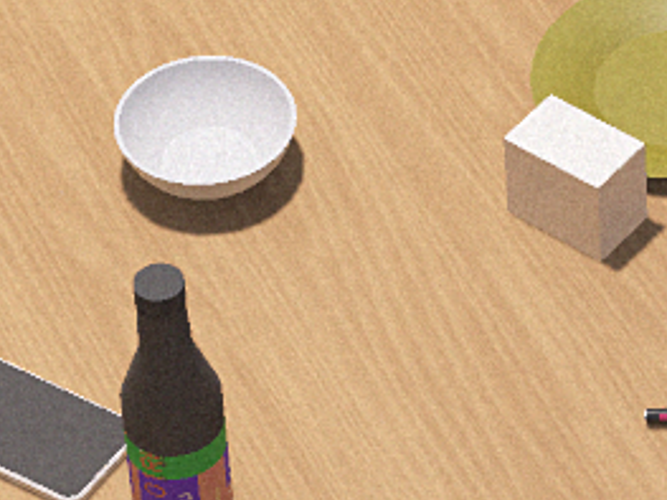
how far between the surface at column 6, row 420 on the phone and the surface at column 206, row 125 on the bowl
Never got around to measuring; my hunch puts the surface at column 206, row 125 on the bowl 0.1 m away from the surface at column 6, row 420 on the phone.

0.3 m

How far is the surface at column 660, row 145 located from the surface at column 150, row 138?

0.3 m

